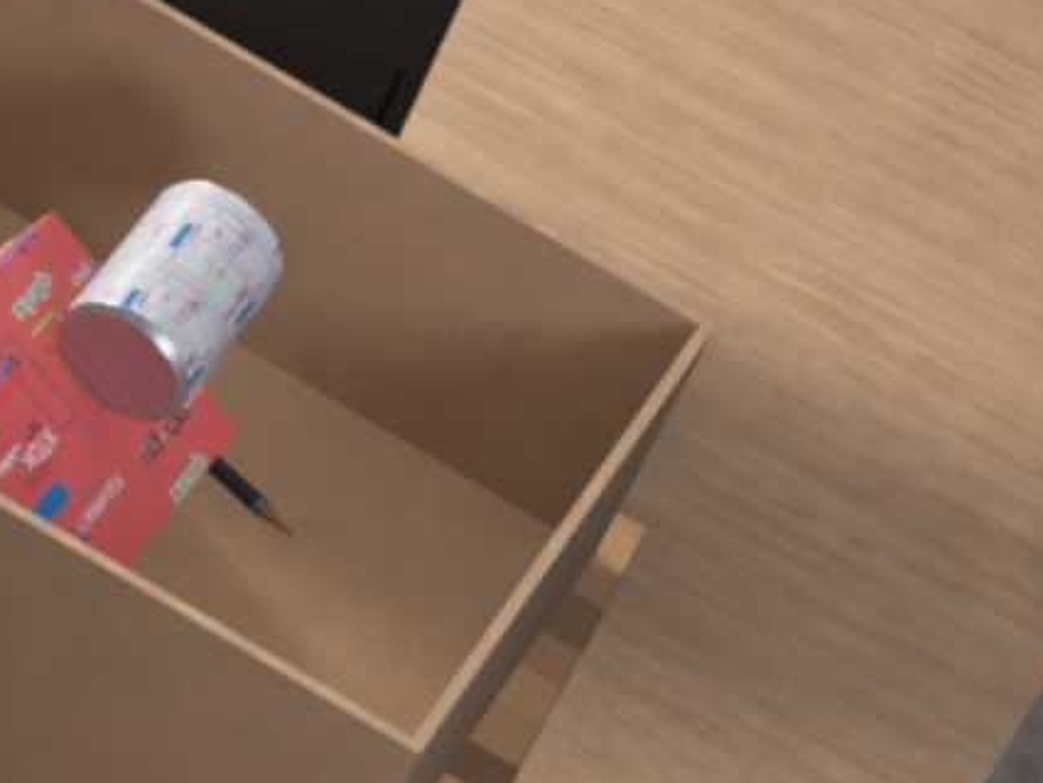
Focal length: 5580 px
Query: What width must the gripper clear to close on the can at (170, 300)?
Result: 0.07 metres
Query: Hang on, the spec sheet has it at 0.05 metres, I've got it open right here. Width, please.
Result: 0.05 metres
